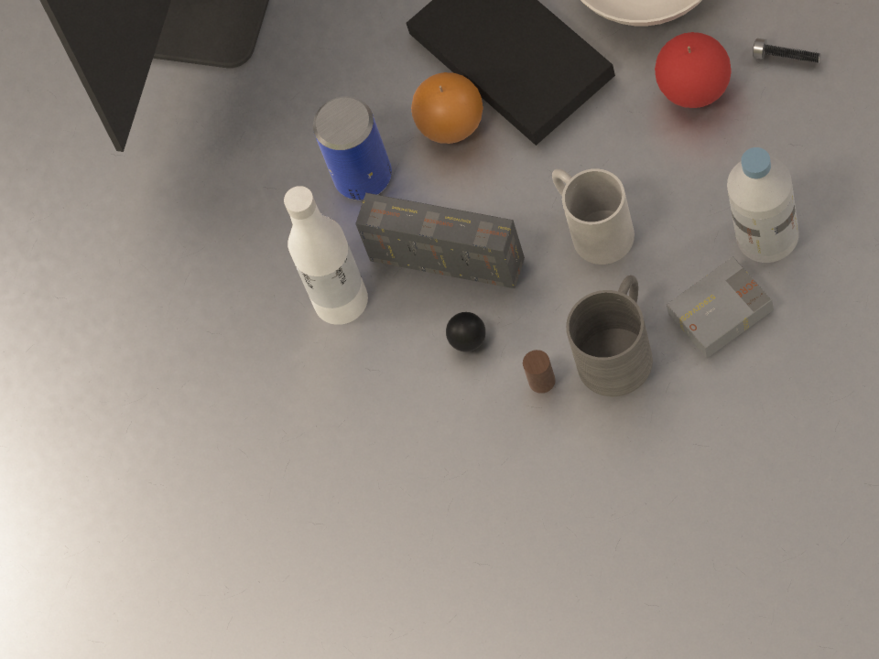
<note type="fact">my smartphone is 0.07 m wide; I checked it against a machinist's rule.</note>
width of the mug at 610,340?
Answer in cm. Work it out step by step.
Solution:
Depth ≈ 351.6 cm
Edges: (570, 346), (645, 331)
Apparent size = √((645 - 570)² + (346 - 331)²) = 76 px
Focal length ≈ 3320 px
Real size = depth × apparent size / focal length = 351.6 × 76 / 3320 = 8.0 cm
